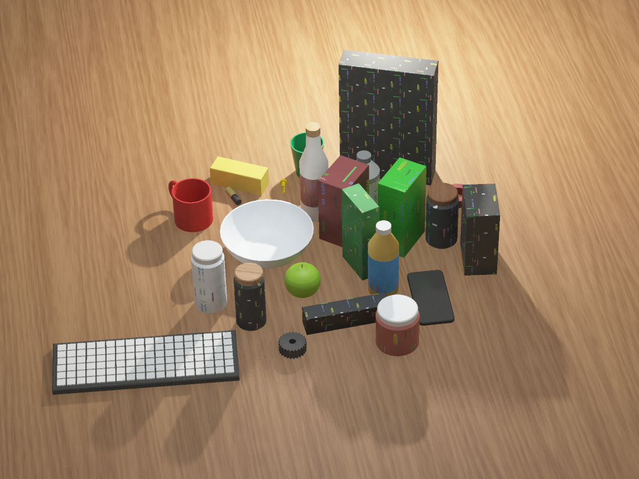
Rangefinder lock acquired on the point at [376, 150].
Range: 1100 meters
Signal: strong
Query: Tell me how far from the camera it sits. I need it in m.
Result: It looks closer to 4.14 meters, so I'd double-check that 1100 meters.
